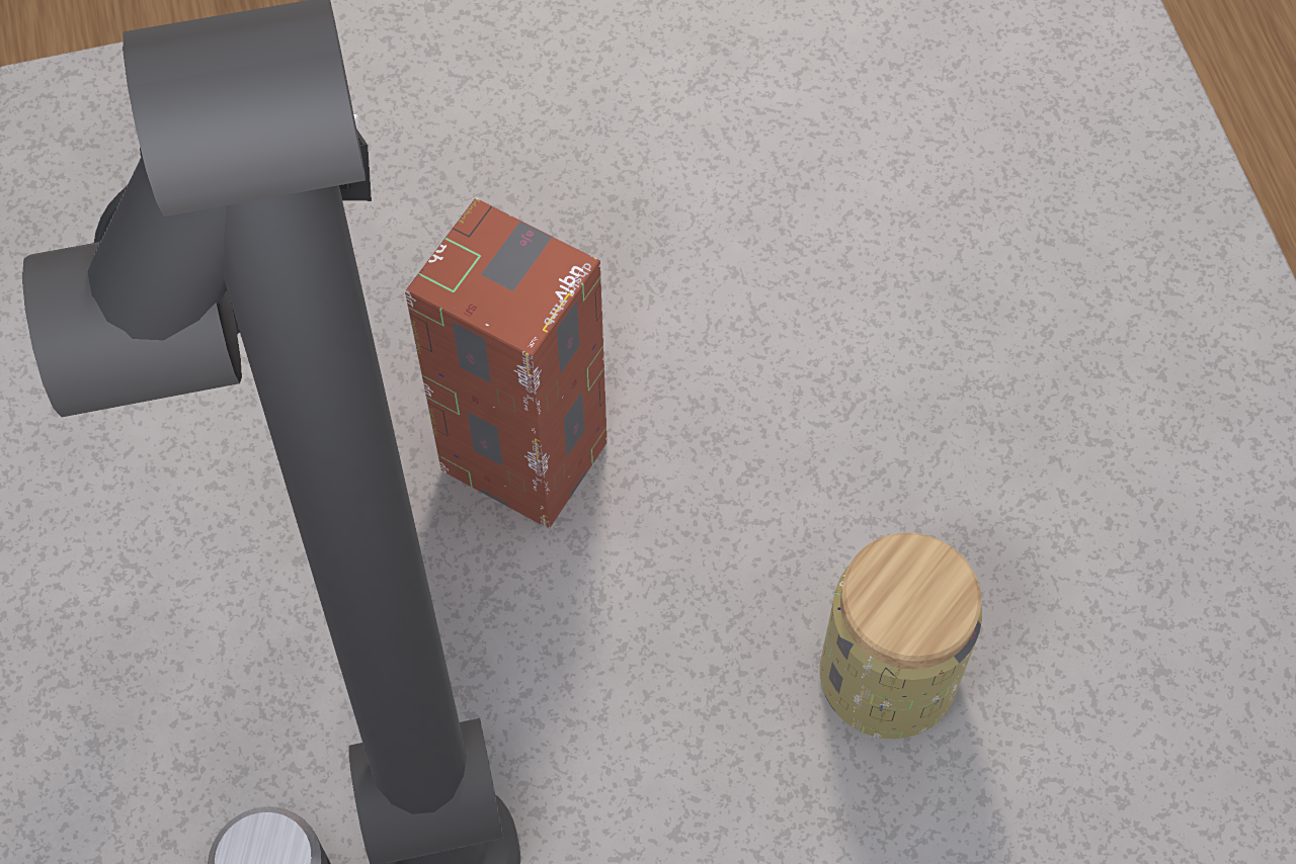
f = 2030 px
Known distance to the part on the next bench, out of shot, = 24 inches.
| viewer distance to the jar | 40 inches |
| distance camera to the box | 39.7 inches |
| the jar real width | 2.9 inches |
